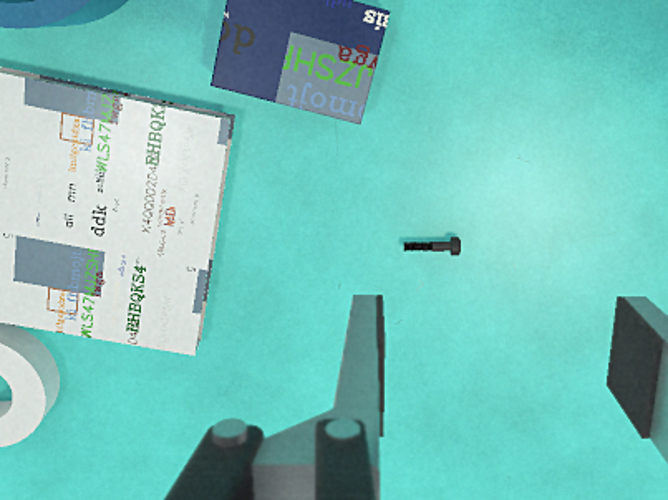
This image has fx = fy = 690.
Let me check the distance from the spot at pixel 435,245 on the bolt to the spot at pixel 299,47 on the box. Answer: about 11.9 cm
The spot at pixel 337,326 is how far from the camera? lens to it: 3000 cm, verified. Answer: It looks closer to 36.8 cm, so I'd double-check that 3000 cm.
